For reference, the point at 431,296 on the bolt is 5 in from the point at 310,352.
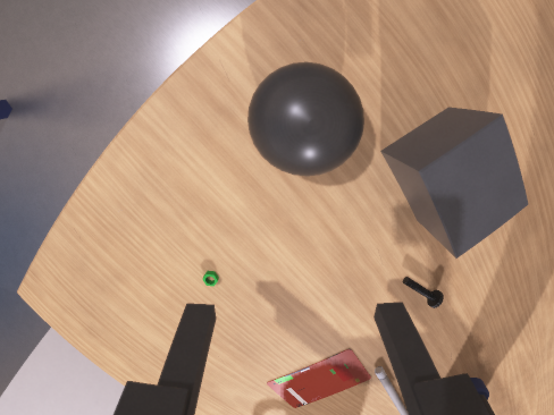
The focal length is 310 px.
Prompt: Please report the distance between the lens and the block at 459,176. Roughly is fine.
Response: 6 in

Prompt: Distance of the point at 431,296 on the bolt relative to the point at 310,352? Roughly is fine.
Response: 5 in

